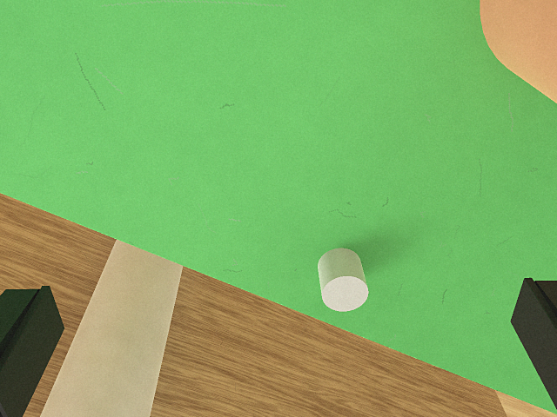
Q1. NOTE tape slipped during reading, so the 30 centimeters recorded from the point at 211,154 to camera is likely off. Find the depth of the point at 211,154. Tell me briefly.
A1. It's roughly 23 centimeters from the lens.

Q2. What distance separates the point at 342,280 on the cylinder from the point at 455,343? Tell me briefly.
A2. My estimate is 11 centimeters.

